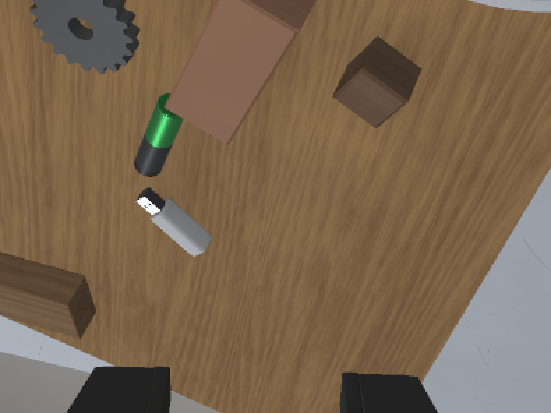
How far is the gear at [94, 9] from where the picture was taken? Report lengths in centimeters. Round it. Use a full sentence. Along the camera's viewing axis, the gear at [94, 9] is 43 cm out.
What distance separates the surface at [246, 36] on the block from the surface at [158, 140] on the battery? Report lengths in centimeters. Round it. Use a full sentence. Going straight from the surface at [246, 36] on the block to the surface at [158, 140] on the battery covers 11 cm.
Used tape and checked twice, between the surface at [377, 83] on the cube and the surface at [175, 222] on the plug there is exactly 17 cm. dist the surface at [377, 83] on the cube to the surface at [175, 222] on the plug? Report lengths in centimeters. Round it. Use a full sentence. The 3D distance between the surface at [377, 83] on the cube and the surface at [175, 222] on the plug comes to 17 cm.
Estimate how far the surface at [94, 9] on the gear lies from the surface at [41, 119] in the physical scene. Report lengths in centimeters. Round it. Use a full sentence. Measured in 3D, the distance from the surface at [94, 9] on the gear to the surface at [41, 119] is 10 cm.
